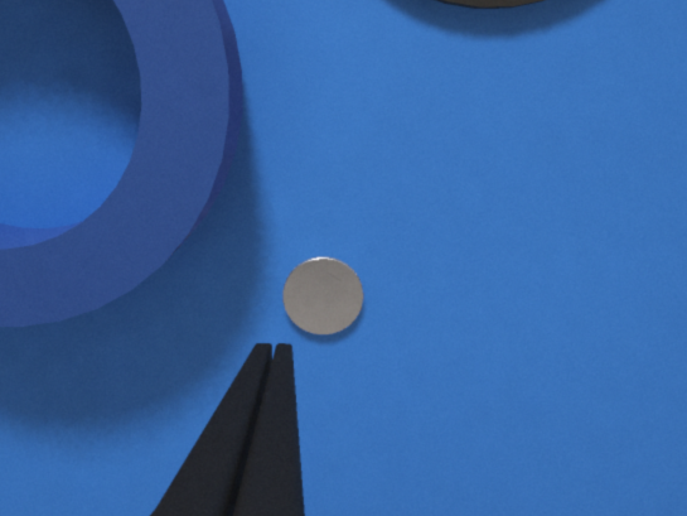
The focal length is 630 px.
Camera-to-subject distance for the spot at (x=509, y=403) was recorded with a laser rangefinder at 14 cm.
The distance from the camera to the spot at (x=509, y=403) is 14 cm.
